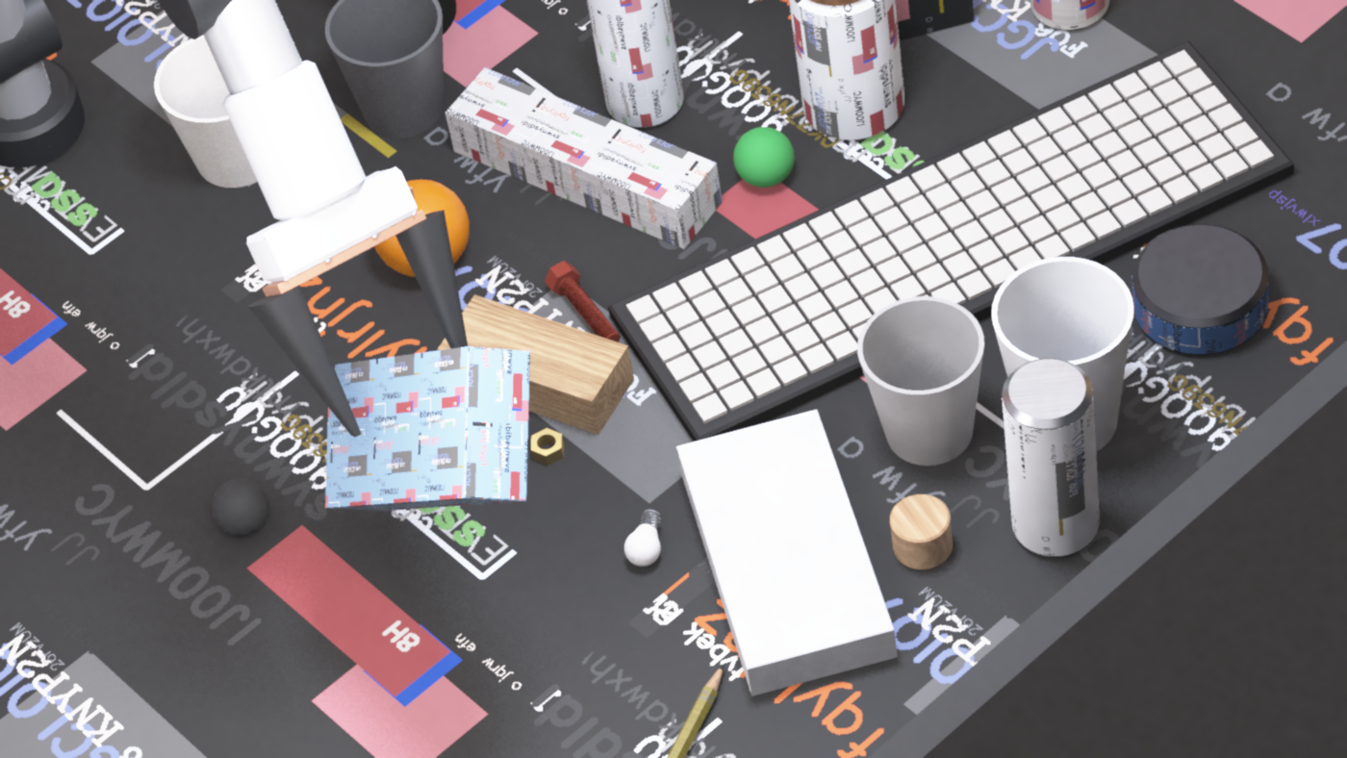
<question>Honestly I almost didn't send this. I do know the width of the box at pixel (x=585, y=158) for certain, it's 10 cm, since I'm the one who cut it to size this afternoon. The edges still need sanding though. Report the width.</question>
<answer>10 cm</answer>
